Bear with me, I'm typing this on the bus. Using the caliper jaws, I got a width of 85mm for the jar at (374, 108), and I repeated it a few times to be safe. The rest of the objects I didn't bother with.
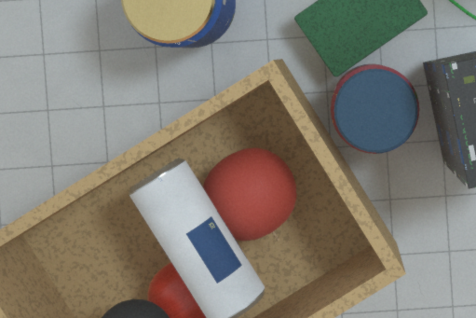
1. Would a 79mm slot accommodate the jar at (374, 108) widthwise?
nope
